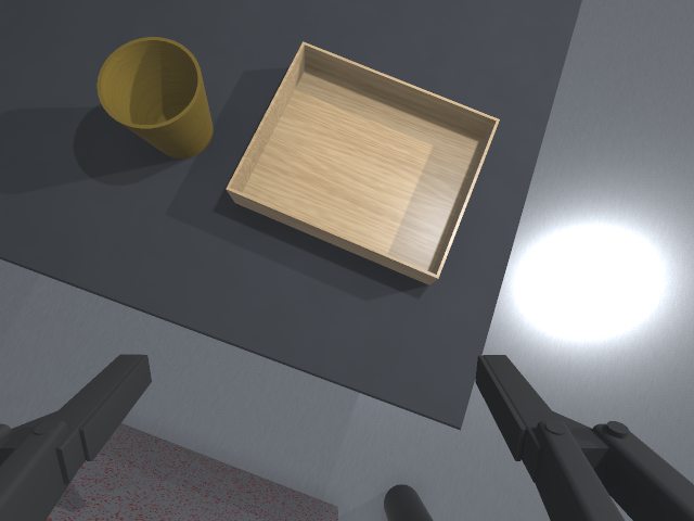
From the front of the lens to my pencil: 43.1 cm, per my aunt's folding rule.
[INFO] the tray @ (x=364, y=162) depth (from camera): 41 cm
